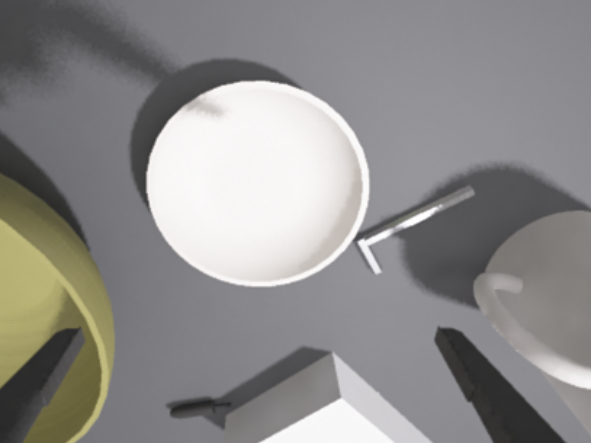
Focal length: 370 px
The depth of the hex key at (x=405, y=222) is 22.1 cm.
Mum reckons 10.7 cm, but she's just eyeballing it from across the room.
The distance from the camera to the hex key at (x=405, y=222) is 22.1 cm.
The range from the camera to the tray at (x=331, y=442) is 32.3 cm.
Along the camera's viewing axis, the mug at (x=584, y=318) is 17.9 cm out.
